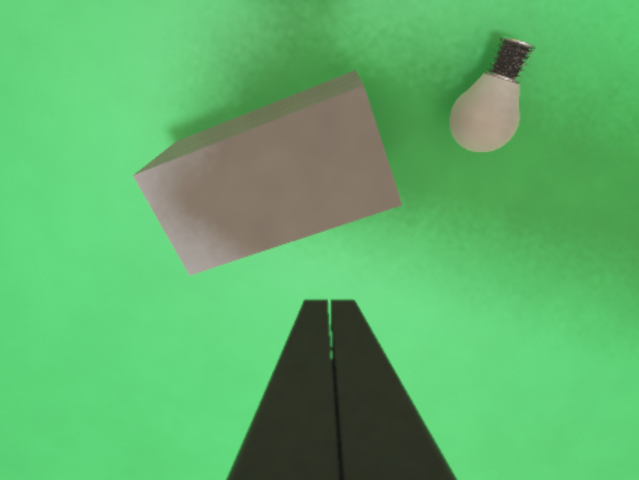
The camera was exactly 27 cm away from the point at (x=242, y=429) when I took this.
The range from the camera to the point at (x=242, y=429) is 27 cm.
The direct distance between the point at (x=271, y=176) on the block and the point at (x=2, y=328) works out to 19 cm.
